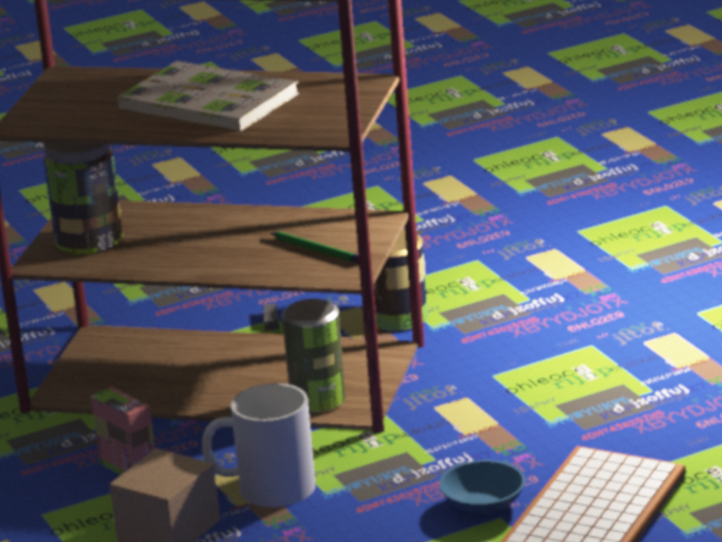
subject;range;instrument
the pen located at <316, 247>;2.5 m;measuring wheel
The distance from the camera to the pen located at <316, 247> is 2.5 m.
